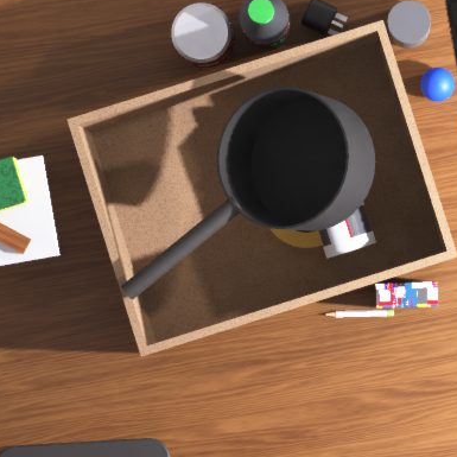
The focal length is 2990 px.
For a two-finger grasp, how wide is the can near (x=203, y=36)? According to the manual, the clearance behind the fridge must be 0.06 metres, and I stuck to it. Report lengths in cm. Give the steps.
Distance from the camera ≈ 367.9 cm
Edges: (180, 12), (227, 59)
Apparent span = √((227 - 180)² + (59 - 12)²) = 66 px
True span = distance from the camera · apparent span / focal length = 367.9 · 66 / 2990 = 8.1 cm
